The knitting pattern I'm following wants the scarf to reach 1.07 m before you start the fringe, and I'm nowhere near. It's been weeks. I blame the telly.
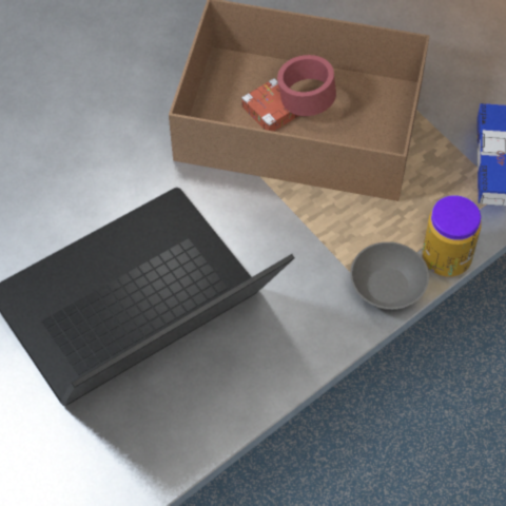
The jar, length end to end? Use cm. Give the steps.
Depth ≈ 190.0 cm
Edge pixels: (444, 275), (460, 196)
Span in the image = sqrt((460 - 444)^2 + (275 - 196)^2) = 81 px
Focal length ≈ 1240 px
True span = depth * span in the image / focal length = 190.0 * 81 / 1240 = 12.4 cm
